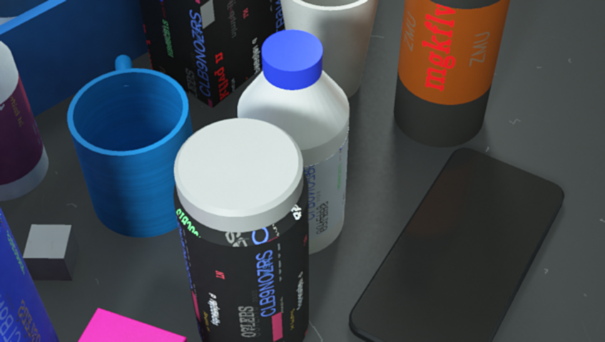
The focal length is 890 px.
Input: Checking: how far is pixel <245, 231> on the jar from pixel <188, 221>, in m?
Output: I'd say 0.026 metres.
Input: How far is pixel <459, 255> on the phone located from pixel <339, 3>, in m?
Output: About 0.193 metres.
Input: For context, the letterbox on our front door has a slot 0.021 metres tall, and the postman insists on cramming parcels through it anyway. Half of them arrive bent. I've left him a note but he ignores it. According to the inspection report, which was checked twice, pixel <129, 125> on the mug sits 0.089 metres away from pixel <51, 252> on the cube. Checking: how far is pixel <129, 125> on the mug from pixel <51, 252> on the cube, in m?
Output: I'll go with the given 0.089 metres.
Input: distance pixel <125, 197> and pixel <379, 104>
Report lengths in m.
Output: It comes to 0.178 metres.
